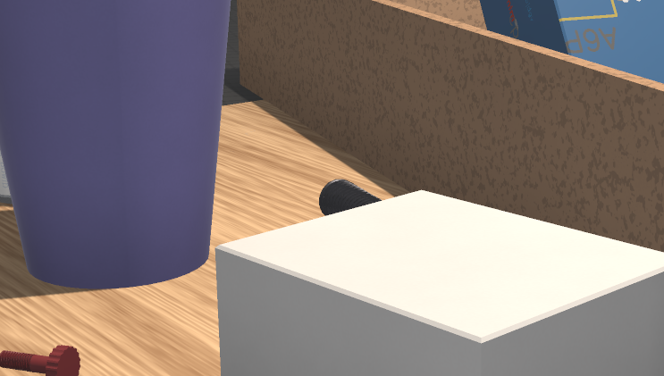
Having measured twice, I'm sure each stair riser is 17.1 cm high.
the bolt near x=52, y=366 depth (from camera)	35.4 cm
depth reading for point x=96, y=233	43.1 cm
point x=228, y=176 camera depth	57.9 cm
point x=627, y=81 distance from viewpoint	37.9 cm
